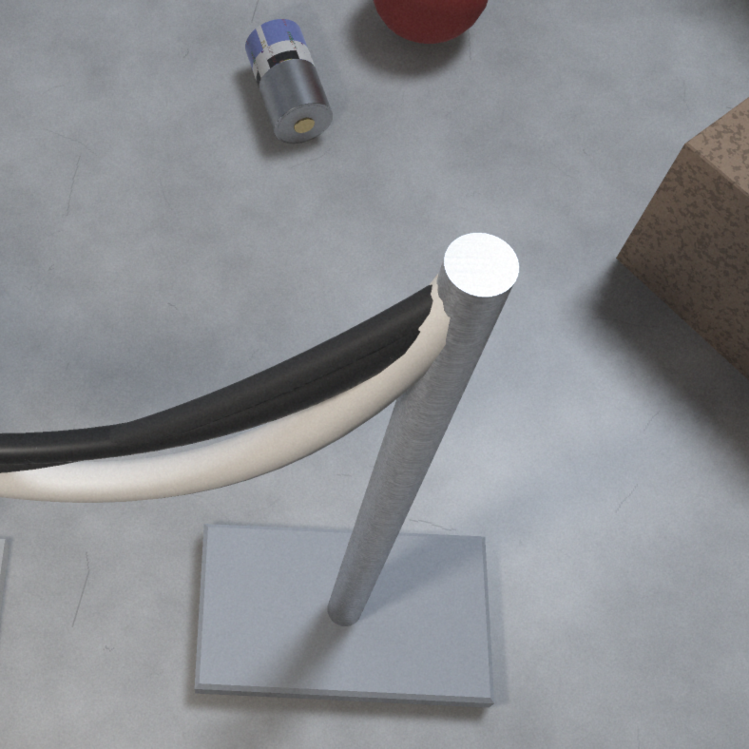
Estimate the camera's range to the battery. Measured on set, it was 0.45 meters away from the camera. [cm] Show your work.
Depth: about 45.0 cm, as given
So the depth is 45.0 cm.
